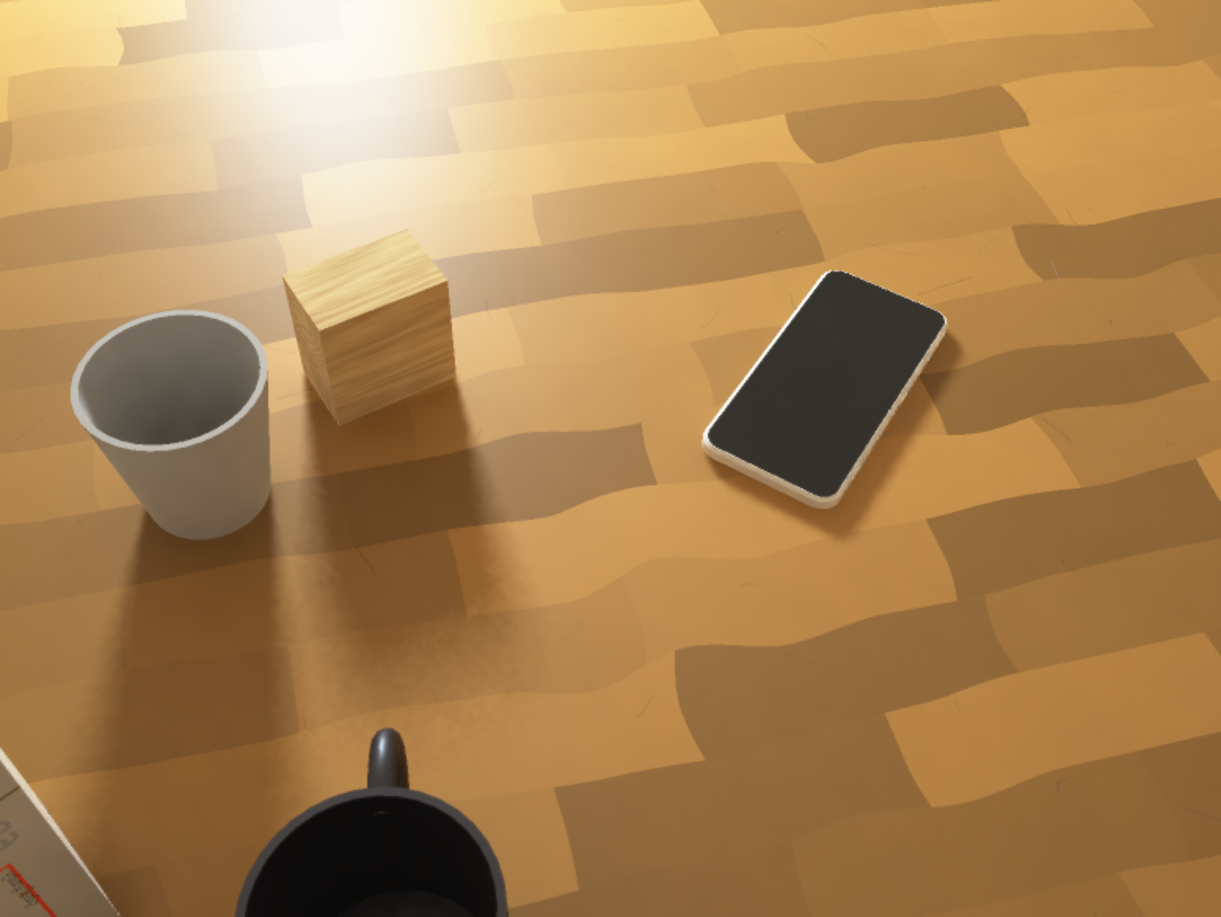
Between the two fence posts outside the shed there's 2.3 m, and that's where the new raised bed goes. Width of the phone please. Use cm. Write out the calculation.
Distance ≈ 63.5 cm
Edge pixels: (768, 348), (887, 424)
Size in the image = √((887 - 768)² + (424 - 348)²) = 141 px
Focal length ≈ 1270 px
Physical size = distance · size in the image / focal length = 63.5 · 141 / 1270 = 7.0 cm
